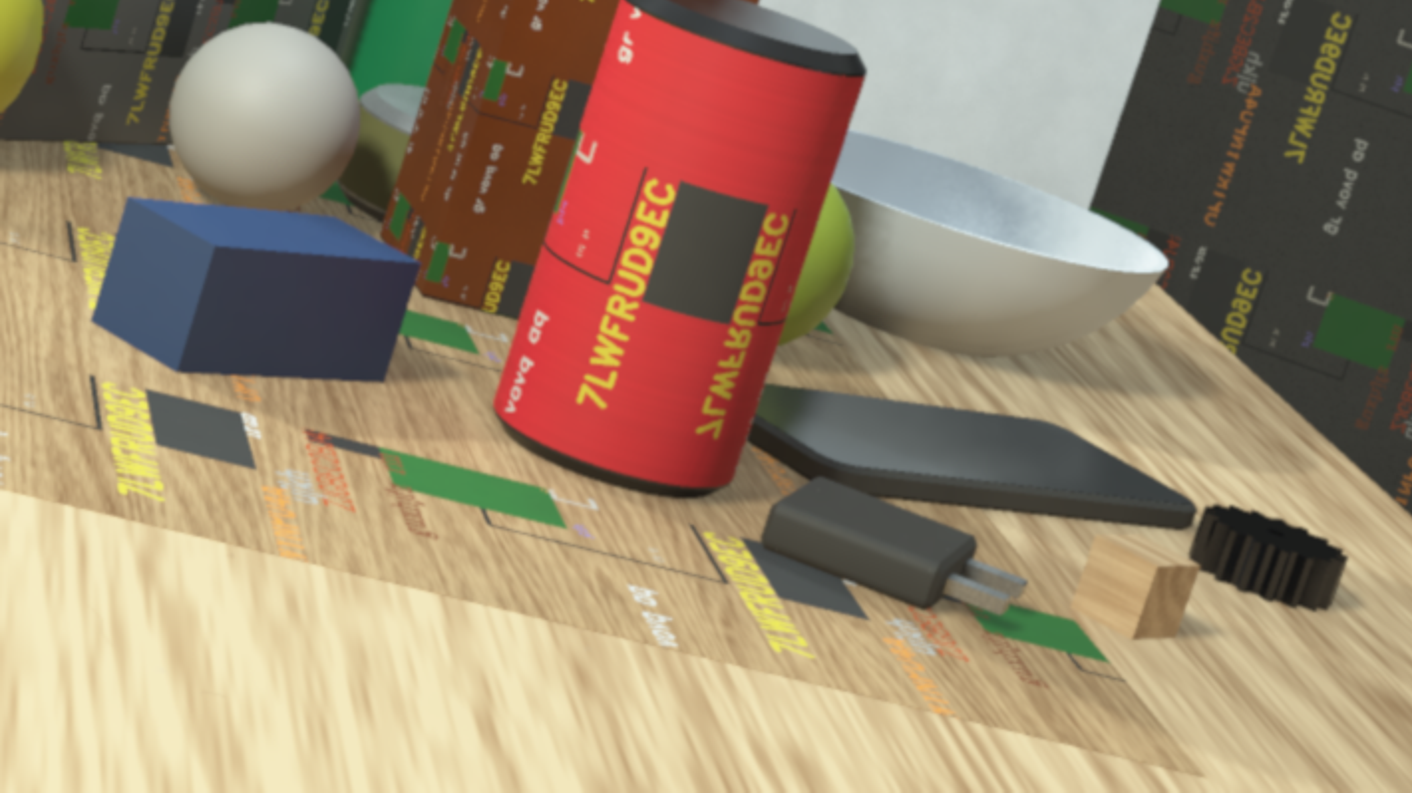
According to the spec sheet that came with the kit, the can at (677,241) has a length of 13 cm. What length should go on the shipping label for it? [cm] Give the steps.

True span ≈ 13.0 cm (as stated)
No estimate is needed, so the answer is 13.0 cm.
